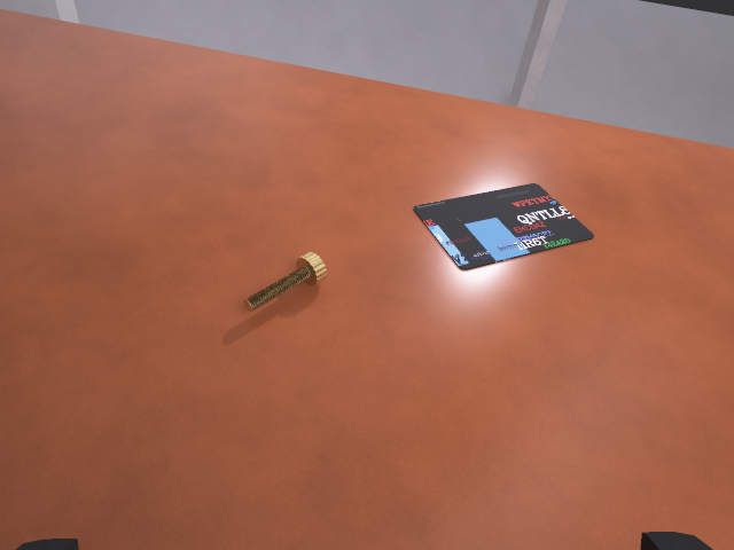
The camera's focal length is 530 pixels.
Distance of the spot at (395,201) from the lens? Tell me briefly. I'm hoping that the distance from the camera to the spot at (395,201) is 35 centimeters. Depth: 29.3 centimeters.
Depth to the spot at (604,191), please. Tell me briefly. Somewhere near 32.1 centimeters.
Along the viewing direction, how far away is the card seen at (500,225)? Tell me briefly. Estimated at 28.5 centimeters.
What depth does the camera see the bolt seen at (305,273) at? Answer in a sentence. It's about 23.2 centimeters away.
